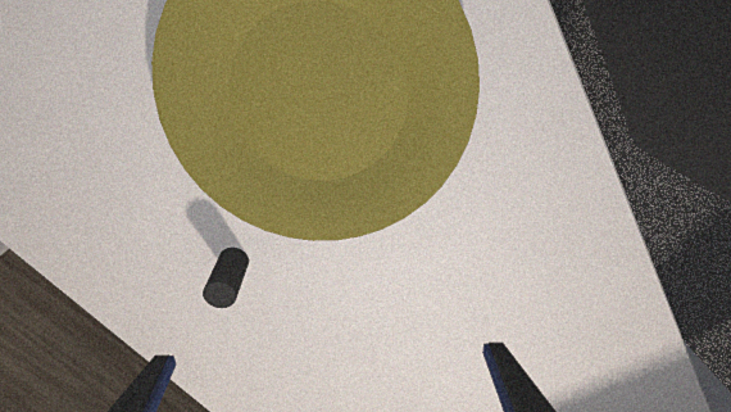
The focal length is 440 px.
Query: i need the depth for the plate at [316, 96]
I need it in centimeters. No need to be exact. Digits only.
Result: 34
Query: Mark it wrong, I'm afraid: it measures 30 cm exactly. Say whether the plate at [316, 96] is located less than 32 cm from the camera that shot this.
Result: Yep.
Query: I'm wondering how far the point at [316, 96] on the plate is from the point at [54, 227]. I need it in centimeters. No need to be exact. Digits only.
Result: 24
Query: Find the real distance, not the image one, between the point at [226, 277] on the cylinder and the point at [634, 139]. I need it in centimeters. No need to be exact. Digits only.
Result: 109
